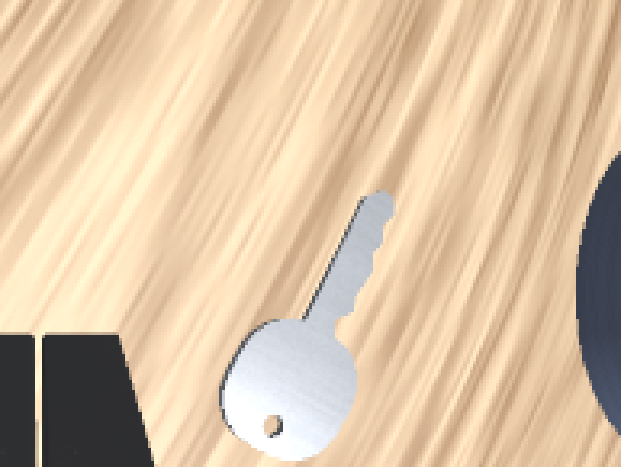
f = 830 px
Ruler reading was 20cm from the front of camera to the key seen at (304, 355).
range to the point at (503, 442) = 22.5cm
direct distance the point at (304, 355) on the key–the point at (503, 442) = 6.8cm
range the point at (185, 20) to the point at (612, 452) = 17.6cm
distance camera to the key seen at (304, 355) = 20cm
